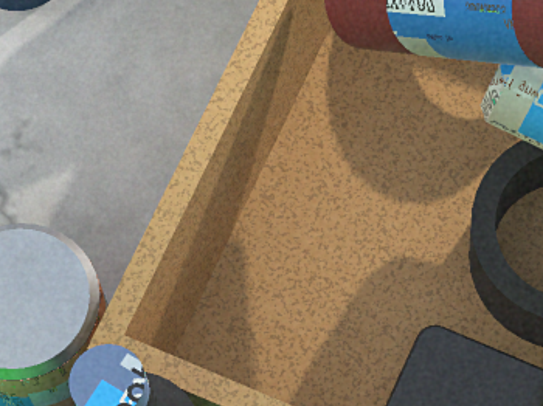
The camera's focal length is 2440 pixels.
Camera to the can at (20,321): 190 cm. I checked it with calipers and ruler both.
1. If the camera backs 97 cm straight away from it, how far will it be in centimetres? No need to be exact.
287
